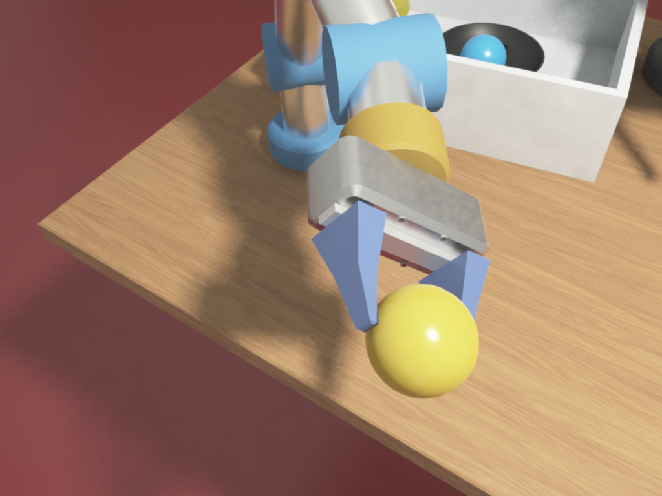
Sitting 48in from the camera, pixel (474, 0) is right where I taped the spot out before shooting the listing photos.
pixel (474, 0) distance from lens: 48in
